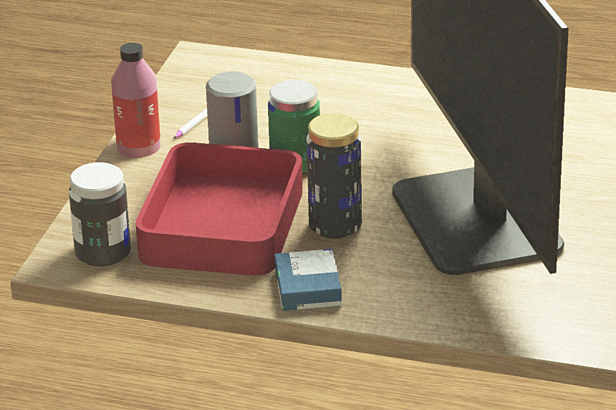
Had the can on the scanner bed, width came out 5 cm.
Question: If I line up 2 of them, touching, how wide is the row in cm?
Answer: That would be 10 cm.

